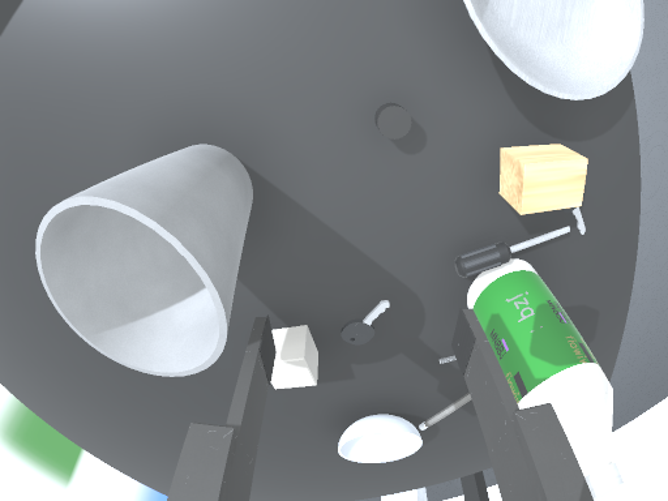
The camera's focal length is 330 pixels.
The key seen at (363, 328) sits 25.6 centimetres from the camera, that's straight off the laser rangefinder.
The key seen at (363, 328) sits 25.6 centimetres from the camera.
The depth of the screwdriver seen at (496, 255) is 20.5 centimetres.
